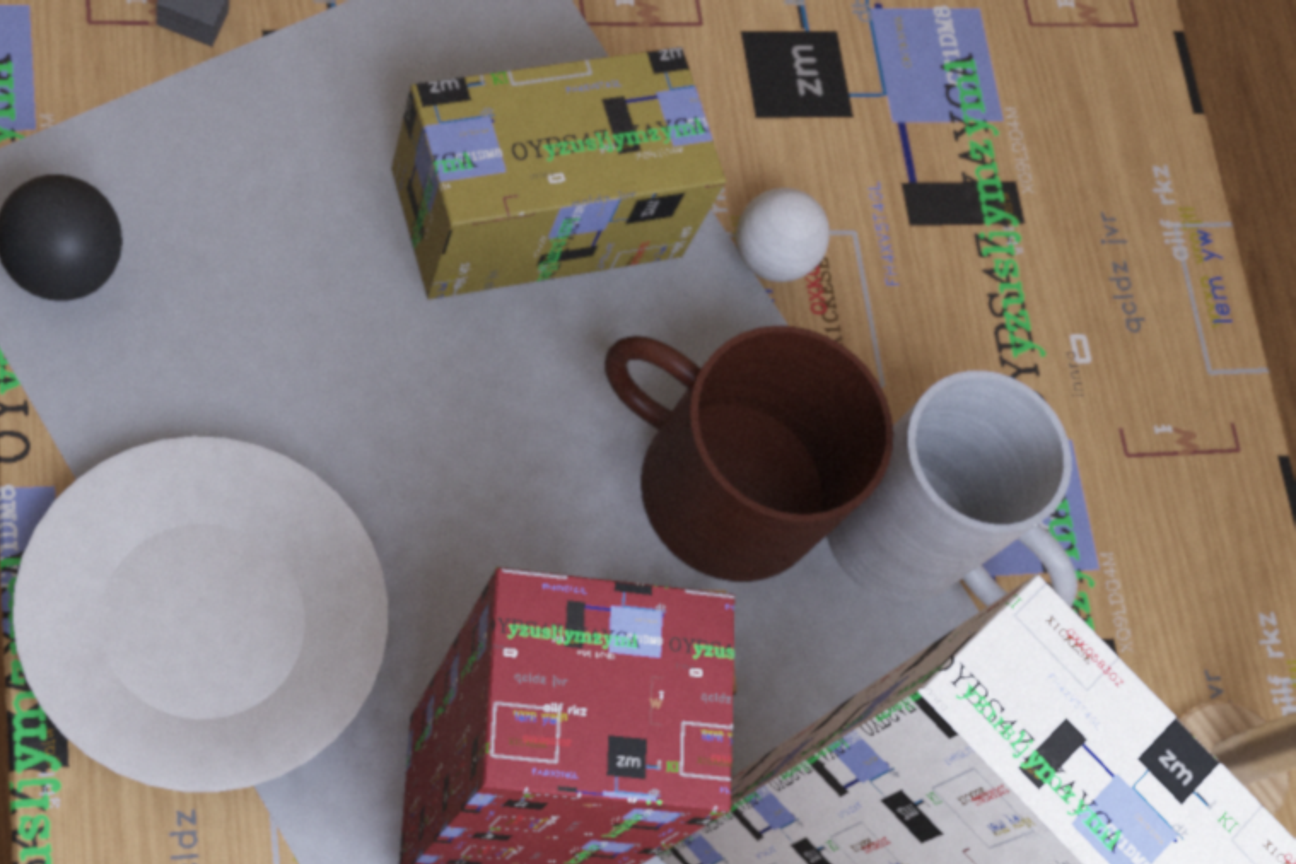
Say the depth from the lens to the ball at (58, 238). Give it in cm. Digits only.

73.2

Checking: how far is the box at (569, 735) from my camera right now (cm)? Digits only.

55

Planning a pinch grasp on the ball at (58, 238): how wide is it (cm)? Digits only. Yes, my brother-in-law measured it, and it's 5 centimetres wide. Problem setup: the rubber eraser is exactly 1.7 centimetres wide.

5

